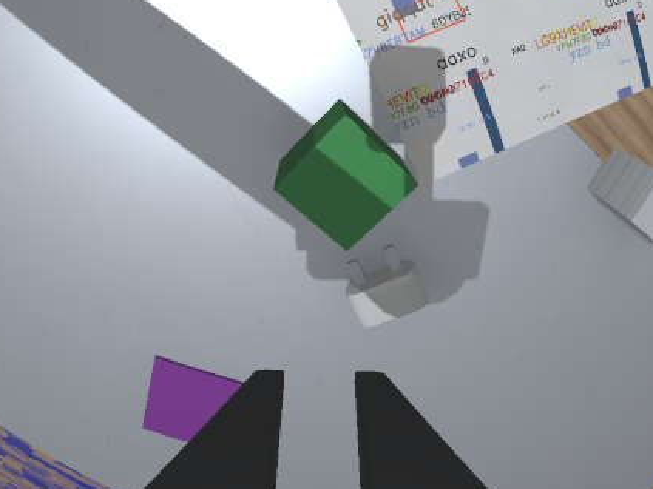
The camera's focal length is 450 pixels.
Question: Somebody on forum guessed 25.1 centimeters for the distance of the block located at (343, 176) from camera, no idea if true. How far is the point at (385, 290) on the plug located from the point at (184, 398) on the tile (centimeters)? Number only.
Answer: 17.7

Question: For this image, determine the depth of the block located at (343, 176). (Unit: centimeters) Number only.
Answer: 19.2

